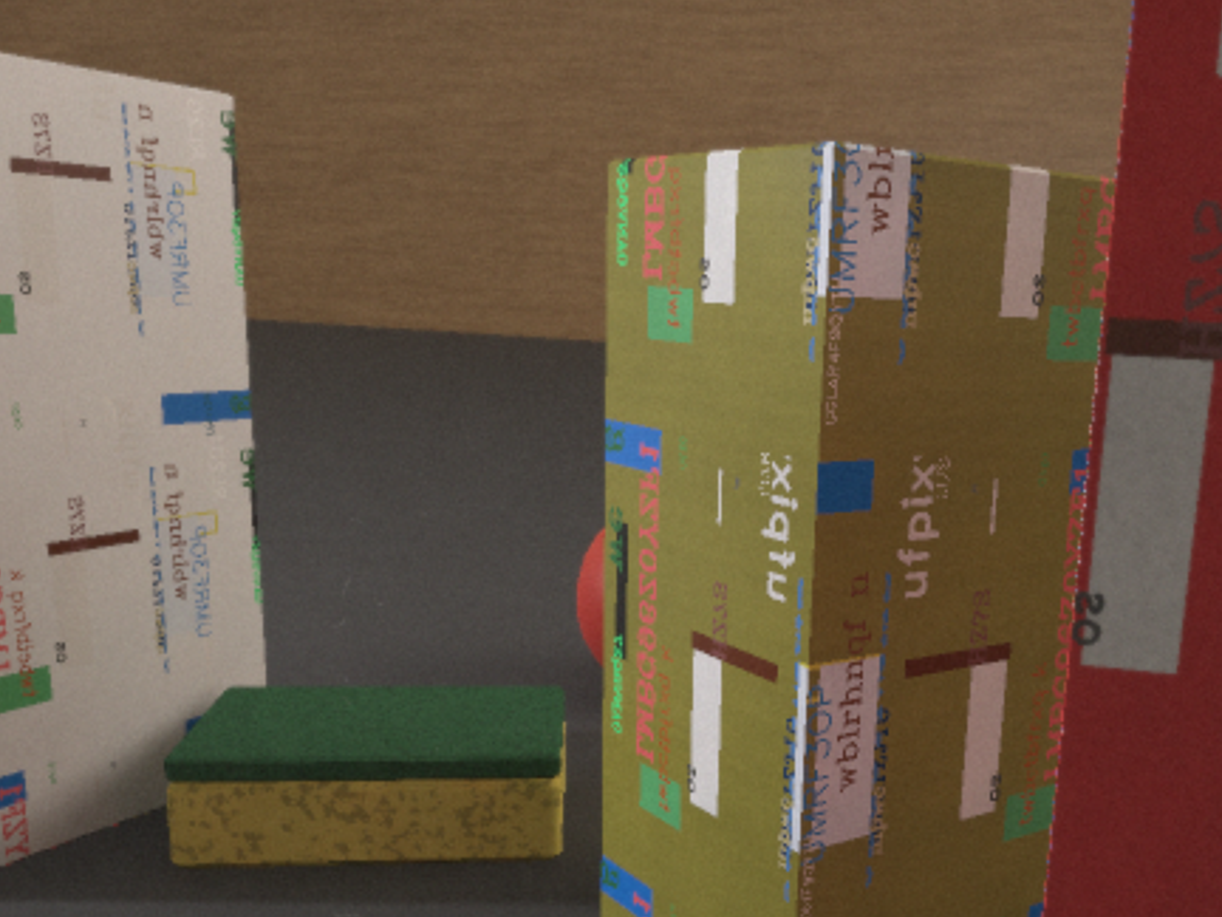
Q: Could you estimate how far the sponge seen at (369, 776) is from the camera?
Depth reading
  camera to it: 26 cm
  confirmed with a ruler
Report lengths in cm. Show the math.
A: Distance from the camera ≈ 26.0 cm (your figure)
So the depth is 26.0 cm.
